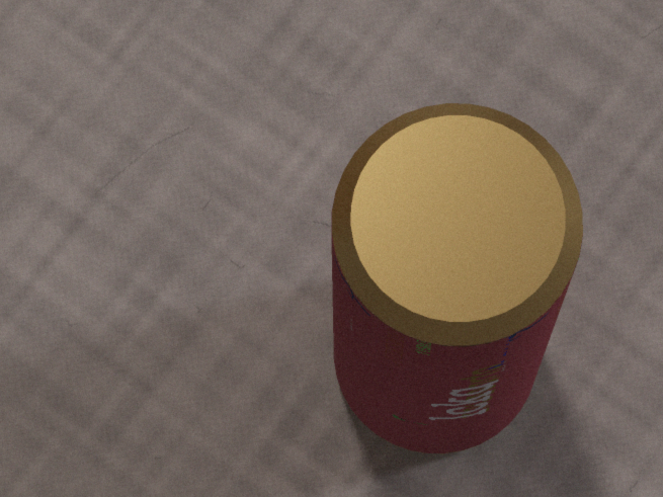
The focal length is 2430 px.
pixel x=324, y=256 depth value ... 64.5 centimetres
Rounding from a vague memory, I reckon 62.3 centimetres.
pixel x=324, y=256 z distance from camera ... 64.5 centimetres
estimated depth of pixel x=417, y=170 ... 51.1 centimetres
